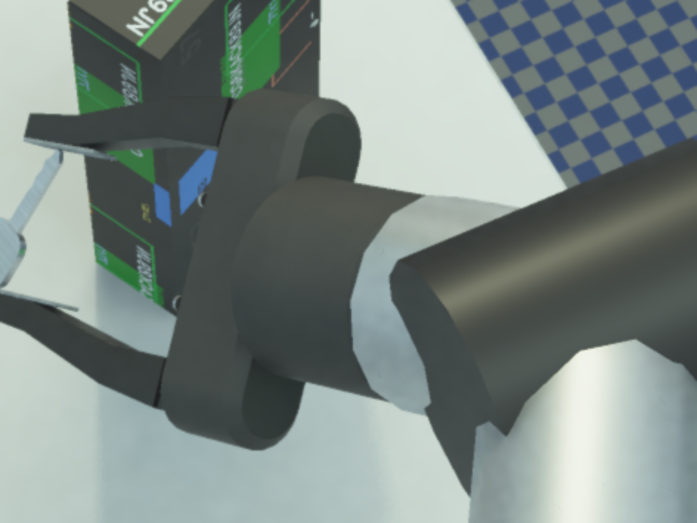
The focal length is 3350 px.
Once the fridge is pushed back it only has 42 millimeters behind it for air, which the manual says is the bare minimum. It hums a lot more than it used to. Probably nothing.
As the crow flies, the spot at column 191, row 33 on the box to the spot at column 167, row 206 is 103 millimeters.
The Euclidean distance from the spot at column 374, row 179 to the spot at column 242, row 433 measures 298 millimeters.
